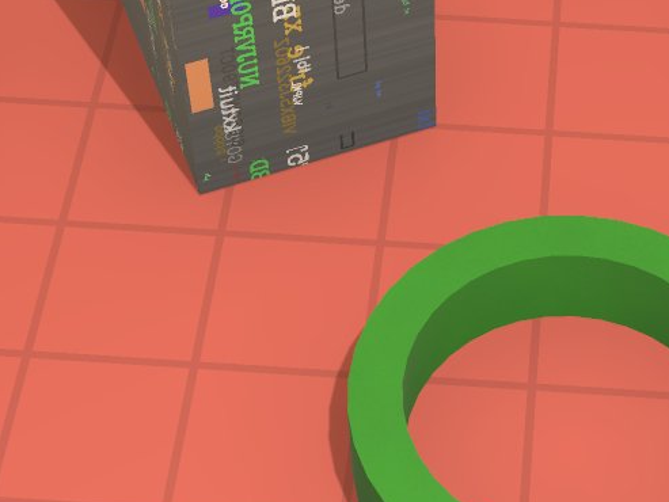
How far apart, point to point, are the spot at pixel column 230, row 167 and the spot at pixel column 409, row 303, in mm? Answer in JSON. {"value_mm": 73}
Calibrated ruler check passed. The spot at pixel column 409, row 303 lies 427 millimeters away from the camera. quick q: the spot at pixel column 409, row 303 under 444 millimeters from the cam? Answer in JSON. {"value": true}
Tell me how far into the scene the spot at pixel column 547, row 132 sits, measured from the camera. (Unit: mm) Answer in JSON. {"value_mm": 485}
